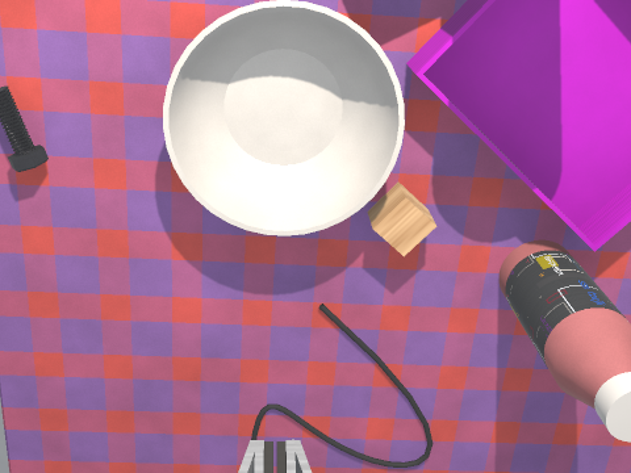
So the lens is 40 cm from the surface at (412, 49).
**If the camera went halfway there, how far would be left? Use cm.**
That would be 20 cm.

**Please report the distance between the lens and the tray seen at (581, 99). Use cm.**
That's 41.4 cm.

